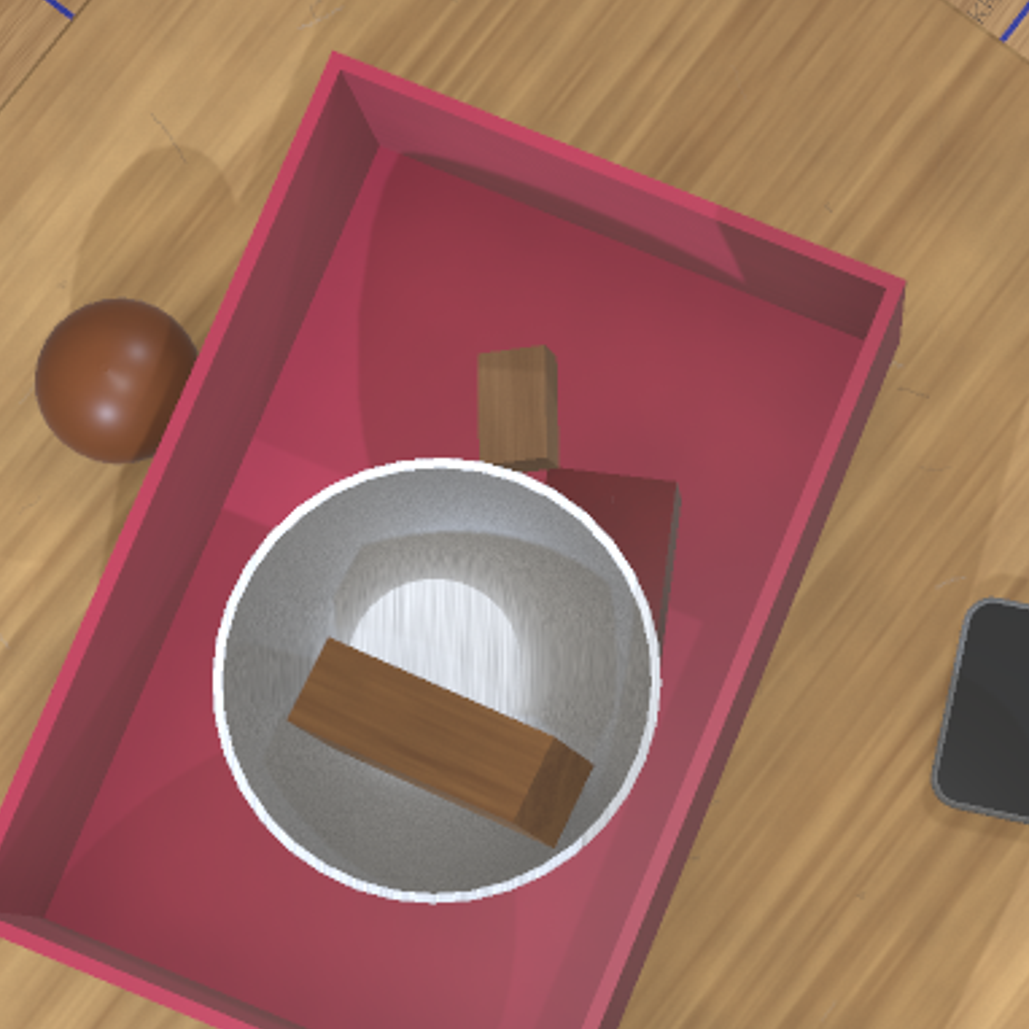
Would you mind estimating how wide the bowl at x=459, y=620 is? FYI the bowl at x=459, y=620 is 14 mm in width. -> That 14 mm doesn't fit this picture. I'd estimate 14cm.
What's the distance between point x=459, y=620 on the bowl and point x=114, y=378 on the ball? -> roughly 14cm
